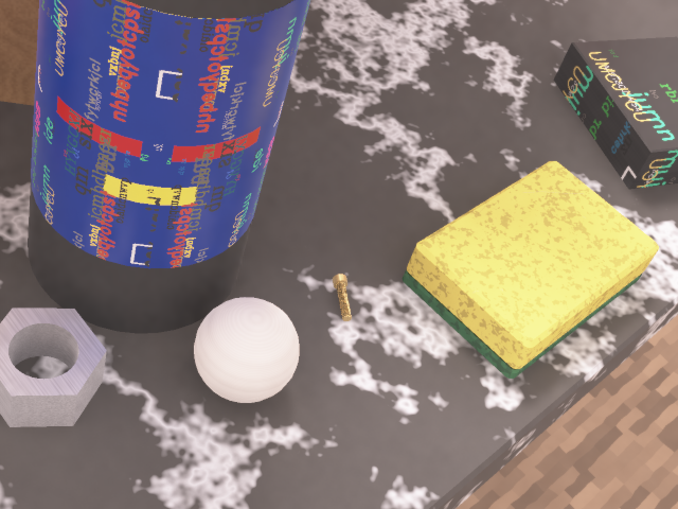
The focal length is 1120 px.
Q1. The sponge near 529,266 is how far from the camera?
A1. 19 inches.

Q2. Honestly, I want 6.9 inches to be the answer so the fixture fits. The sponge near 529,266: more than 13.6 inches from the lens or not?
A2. Yes.

